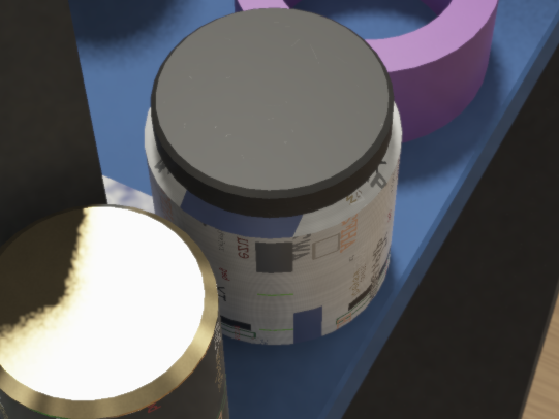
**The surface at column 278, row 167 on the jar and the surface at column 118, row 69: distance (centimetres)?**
17.4 centimeters

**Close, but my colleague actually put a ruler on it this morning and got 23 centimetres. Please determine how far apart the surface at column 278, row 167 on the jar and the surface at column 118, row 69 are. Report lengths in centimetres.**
23 centimeters

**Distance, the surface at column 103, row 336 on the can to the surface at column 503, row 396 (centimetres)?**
110.5 centimeters

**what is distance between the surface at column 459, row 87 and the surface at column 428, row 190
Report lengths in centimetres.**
5.9 centimeters

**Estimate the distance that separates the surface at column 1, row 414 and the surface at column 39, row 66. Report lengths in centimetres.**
14.4 centimeters

